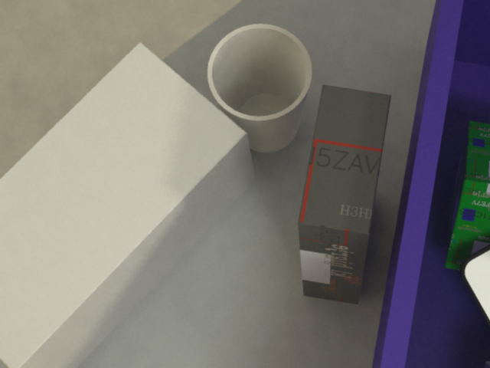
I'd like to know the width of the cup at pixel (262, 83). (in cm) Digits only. 6.8
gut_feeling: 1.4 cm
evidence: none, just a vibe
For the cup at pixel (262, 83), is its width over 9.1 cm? no
